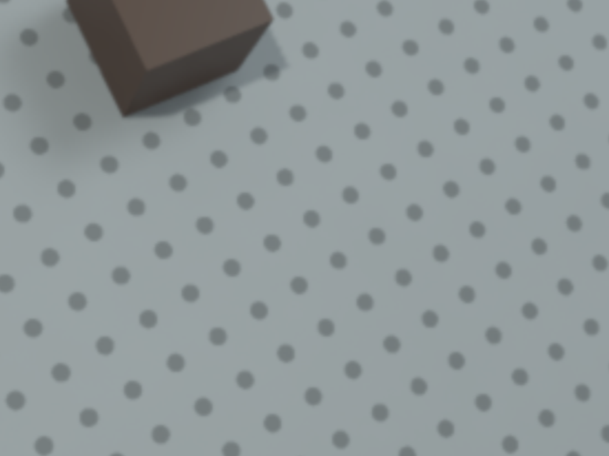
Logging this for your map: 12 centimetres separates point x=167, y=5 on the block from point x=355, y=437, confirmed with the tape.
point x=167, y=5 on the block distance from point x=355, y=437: 12 centimetres
